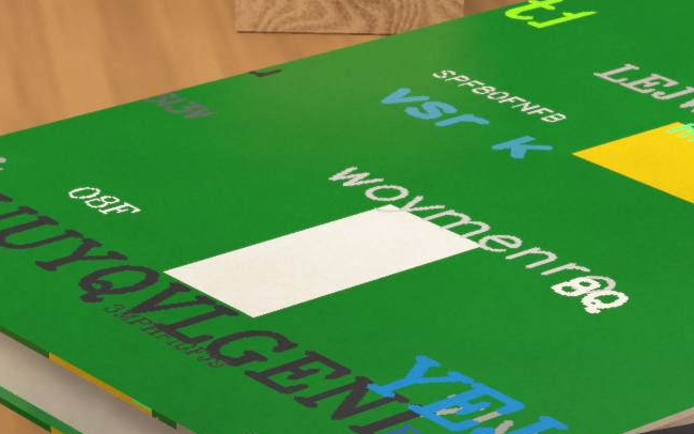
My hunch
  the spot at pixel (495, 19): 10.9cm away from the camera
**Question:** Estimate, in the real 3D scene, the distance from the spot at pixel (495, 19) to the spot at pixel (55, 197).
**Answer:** 10.8cm

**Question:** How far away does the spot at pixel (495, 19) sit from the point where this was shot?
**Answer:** 57.9cm

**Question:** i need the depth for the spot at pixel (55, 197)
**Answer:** 50.1cm

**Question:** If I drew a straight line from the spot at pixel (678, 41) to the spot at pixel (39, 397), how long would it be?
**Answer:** 15.7cm

